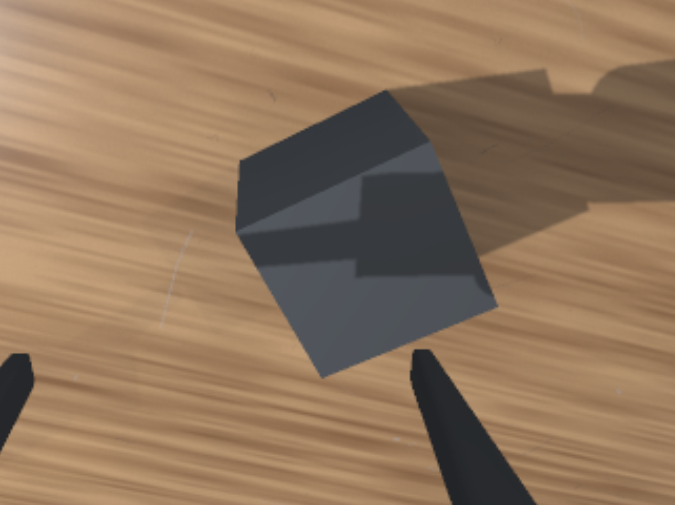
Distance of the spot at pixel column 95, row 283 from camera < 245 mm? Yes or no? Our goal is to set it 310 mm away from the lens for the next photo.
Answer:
Yes.
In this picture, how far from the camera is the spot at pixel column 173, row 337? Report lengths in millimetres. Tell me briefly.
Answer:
173 mm from the camera.
